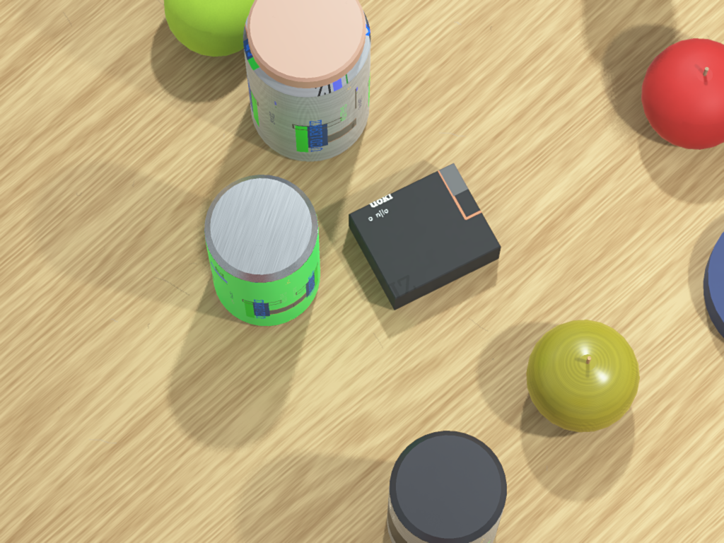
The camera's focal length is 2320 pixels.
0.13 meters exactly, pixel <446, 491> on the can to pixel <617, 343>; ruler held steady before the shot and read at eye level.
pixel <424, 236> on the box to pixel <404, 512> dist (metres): 0.18
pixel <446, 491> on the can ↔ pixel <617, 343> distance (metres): 0.13
